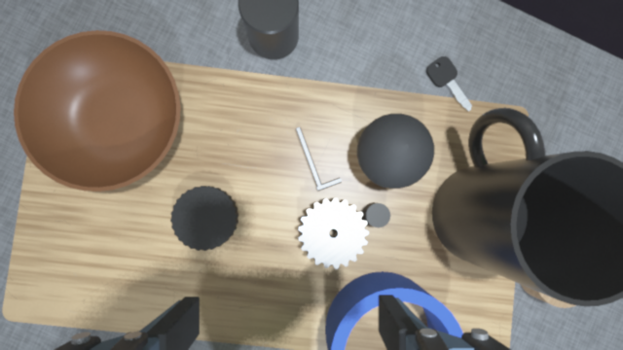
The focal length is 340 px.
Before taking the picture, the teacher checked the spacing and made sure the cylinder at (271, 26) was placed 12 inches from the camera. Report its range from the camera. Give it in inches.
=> 12
